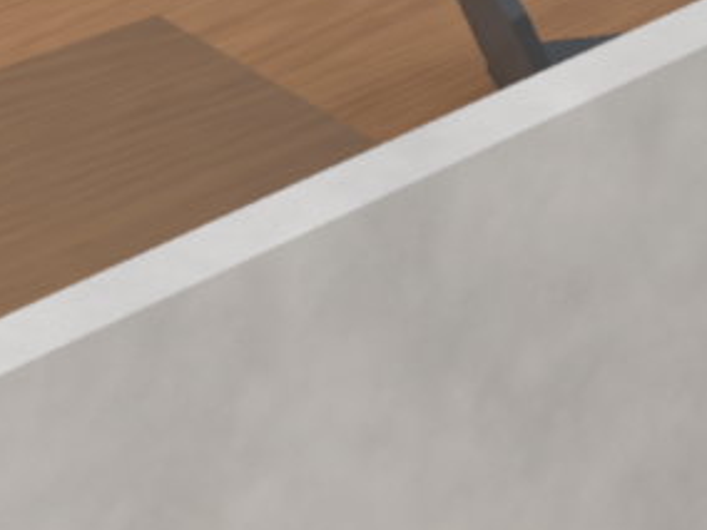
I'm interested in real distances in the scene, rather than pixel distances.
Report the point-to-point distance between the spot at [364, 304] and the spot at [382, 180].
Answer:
Around 33 millimetres
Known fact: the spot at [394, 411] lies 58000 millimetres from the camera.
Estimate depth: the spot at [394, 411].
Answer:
58000 millimetres can't be right. It looks like about 982 millimetres.
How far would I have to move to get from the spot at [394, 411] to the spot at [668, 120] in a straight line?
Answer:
Around 117 millimetres
